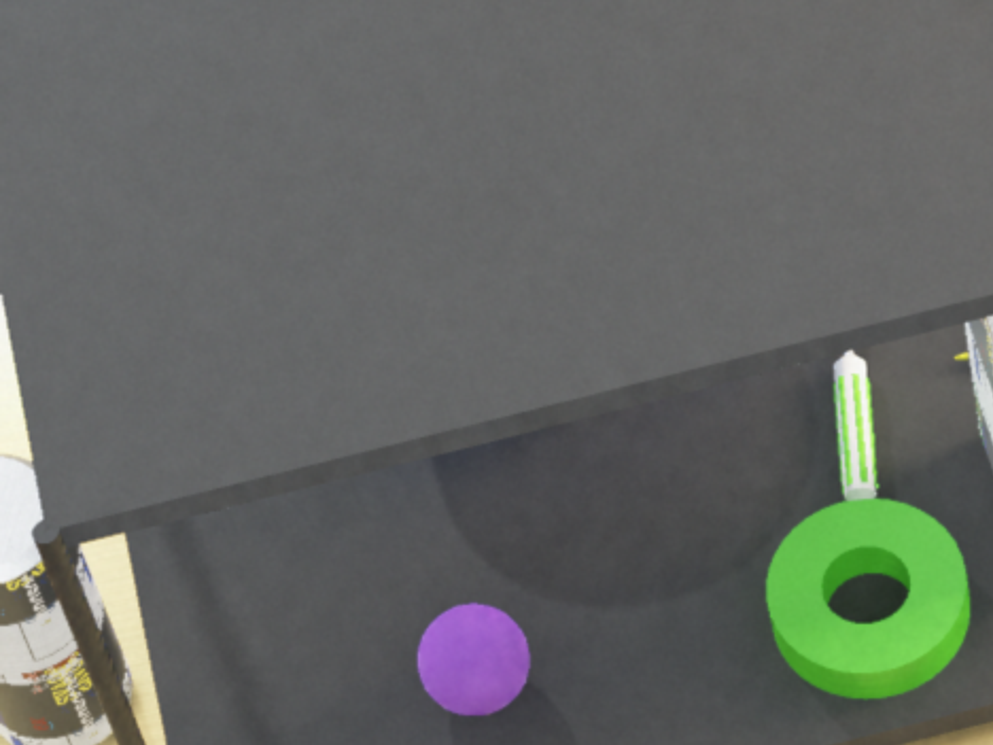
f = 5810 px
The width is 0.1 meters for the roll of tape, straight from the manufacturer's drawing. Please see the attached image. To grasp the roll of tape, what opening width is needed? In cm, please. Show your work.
Physical span ≈ 10.0 cm (as stated)
Answer: 10.0 cm
